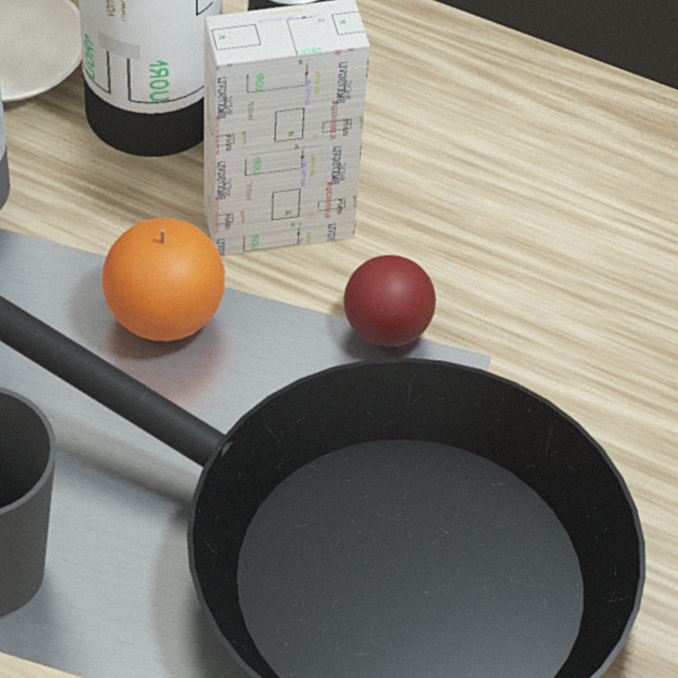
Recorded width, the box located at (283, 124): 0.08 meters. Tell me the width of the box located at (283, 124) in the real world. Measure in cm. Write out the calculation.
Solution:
Physical span ≈ 8.0 cm (from the question)
So the width is 8.0 cm.
